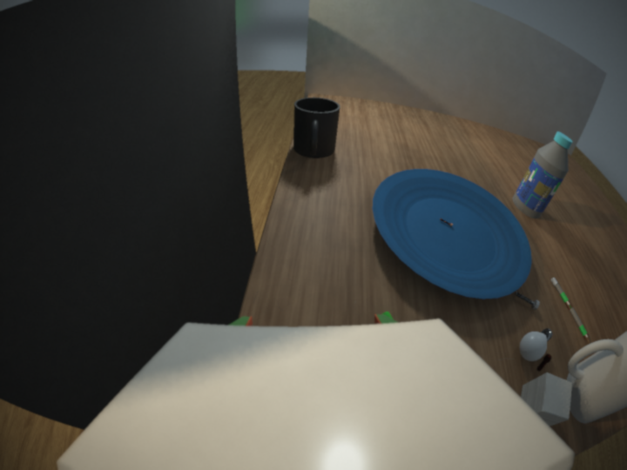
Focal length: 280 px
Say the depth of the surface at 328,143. Approximately 0.423 m.
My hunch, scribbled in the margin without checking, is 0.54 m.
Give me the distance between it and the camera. Roughly 0.423 m from the viewpoint.
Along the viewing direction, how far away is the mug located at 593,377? The depth is 0.153 m.
